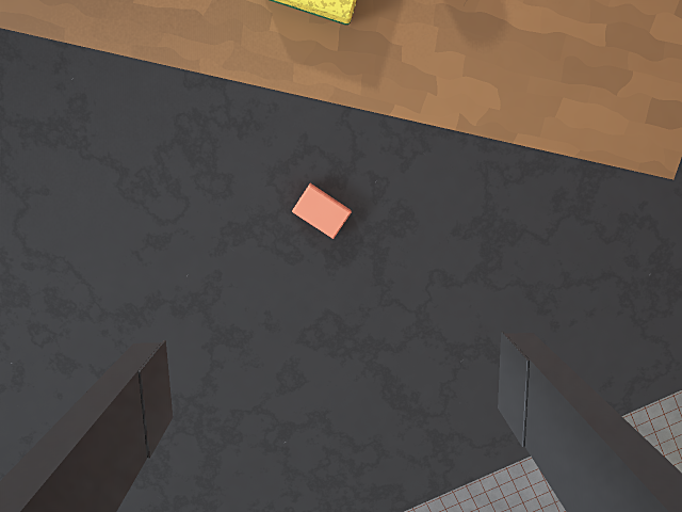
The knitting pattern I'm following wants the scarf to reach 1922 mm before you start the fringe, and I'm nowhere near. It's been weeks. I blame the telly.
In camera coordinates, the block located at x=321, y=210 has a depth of 414 mm.
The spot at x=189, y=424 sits 470 mm from the camera.
